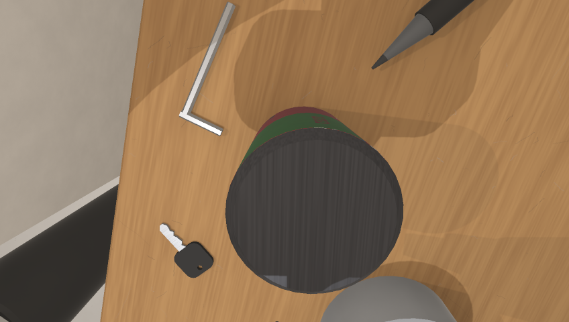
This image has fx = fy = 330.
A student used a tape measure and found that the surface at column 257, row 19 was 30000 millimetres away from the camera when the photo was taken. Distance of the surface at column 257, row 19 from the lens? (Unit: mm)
That 30000 millimetres doesn't fit this picture. I'd estimate 217 millimetres.
